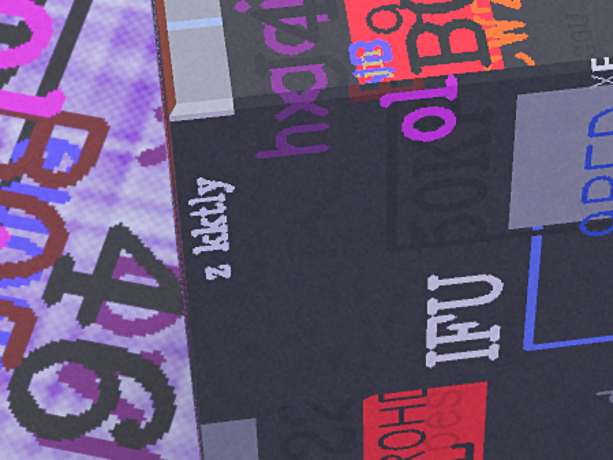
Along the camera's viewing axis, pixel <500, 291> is 27.9 cm out.
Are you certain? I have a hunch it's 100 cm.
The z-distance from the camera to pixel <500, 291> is 27.9 cm.
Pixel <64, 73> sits 45.3 cm from the camera.
